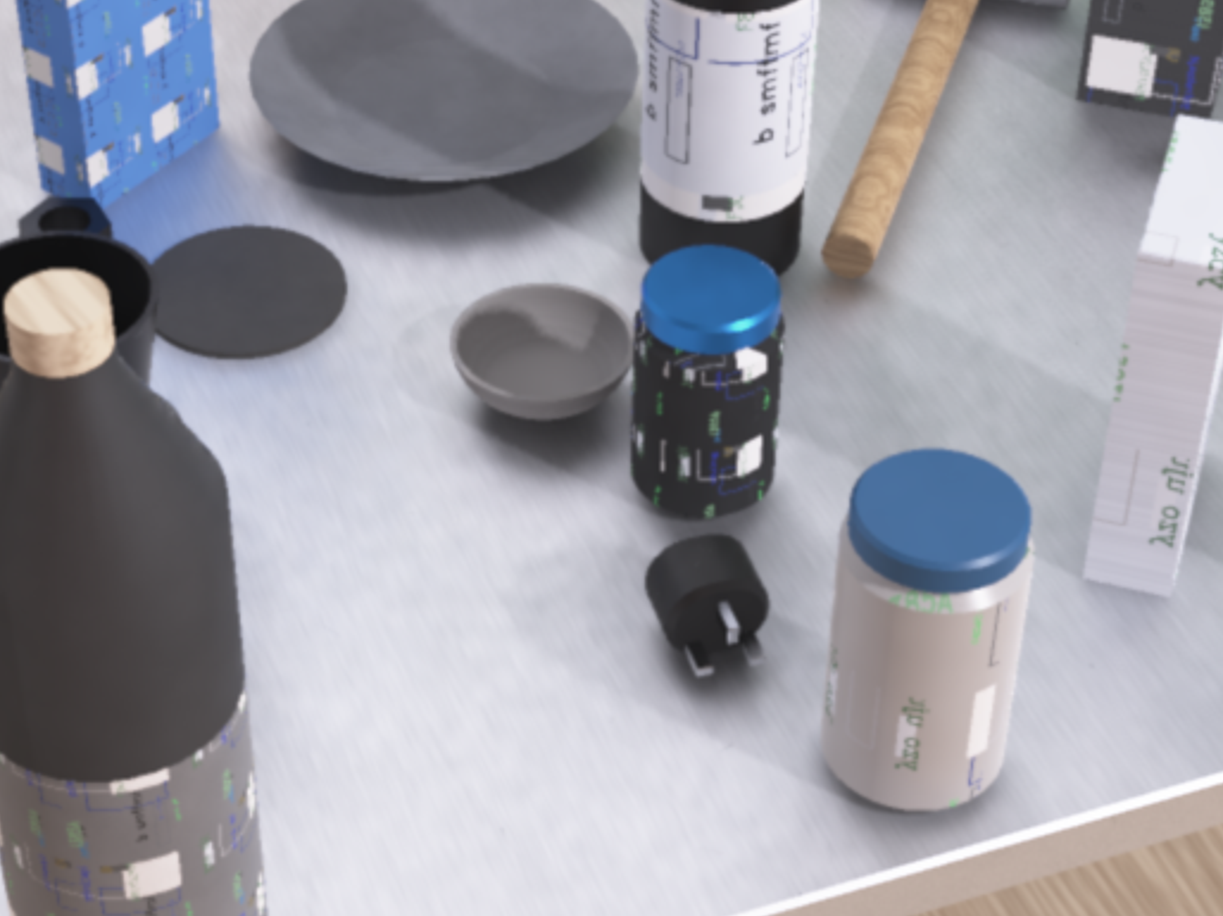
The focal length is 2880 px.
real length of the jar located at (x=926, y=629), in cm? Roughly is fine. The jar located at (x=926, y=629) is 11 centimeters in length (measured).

That's given as 11 centimeters.

